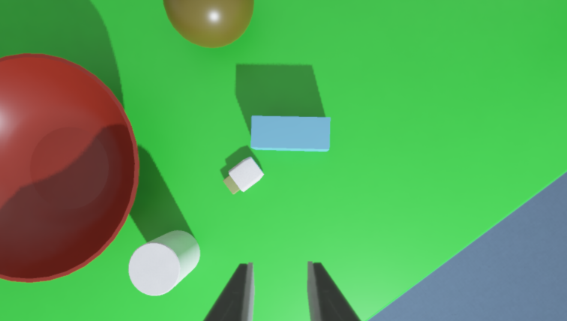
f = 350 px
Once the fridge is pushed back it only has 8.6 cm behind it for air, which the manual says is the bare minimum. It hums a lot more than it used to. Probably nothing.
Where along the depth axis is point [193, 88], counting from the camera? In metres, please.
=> 0.301
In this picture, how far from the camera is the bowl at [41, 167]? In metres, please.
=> 0.301
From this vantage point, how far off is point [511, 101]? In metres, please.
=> 0.288
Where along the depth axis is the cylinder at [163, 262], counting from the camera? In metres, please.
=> 0.247
